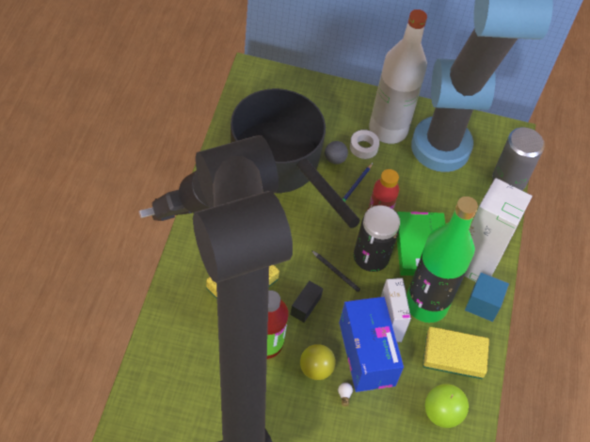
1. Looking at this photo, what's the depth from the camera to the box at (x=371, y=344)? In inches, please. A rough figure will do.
about 62 inches
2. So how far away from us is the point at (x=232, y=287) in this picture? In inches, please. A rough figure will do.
about 40 inches
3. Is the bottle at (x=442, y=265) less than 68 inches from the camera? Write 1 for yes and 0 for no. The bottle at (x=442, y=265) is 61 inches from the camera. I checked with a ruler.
1
